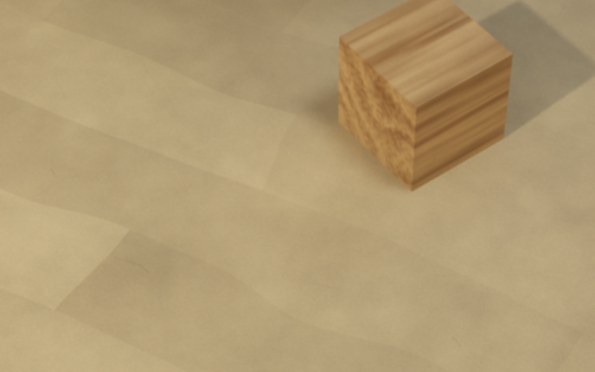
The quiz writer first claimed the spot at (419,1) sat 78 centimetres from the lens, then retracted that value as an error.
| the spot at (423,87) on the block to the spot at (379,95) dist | 2.2 centimetres |
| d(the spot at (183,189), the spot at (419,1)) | 12.5 centimetres |
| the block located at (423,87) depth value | 74.1 centimetres |
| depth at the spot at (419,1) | 77.4 centimetres |
